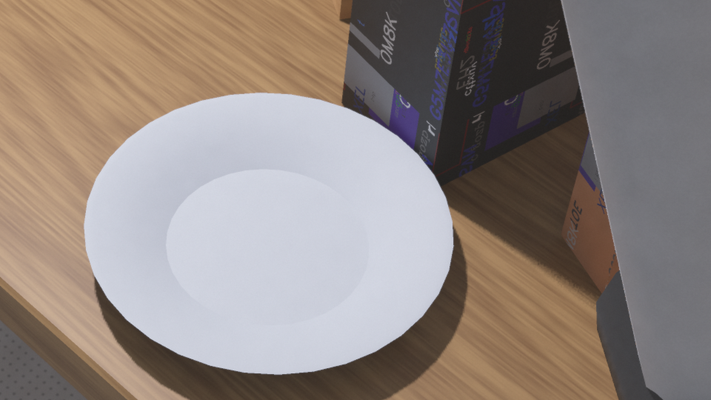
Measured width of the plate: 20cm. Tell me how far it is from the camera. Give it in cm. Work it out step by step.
True size ≈ 20.0 cm (given)
Endpoints: (84, 223), (453, 243)
Size in the image = √((453 − 84)² + (243 − 223)²) = 370 px
Focal length ≈ 1640 px
Distance from the camera = focal length × true size / size in the image = 1640 × 20.0 / 370 = 88.6 cm
